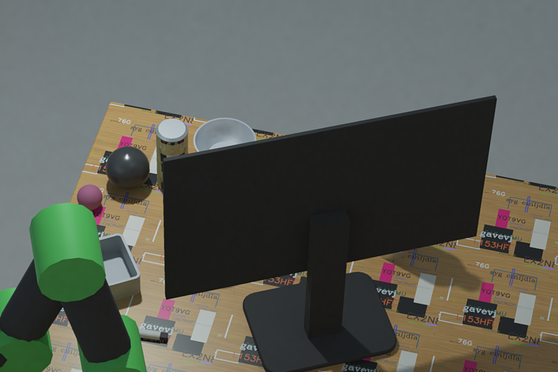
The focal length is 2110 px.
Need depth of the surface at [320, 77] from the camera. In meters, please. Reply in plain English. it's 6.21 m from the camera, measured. From what you told me, 6.21 m.
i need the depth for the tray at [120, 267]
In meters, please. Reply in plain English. That's 4.47 m.
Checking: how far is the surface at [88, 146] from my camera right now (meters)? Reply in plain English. Depth: 6 m.
